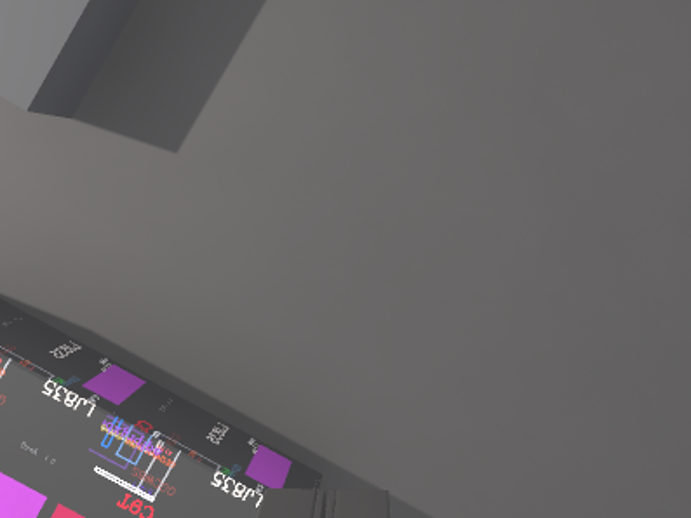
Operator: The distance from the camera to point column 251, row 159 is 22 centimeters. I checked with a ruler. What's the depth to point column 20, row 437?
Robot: The depth is 20 centimeters.
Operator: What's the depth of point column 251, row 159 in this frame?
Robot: 22 centimeters.
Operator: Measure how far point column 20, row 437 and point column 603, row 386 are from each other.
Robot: 16 centimeters
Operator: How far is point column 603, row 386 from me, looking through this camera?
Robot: That's 22 centimeters.
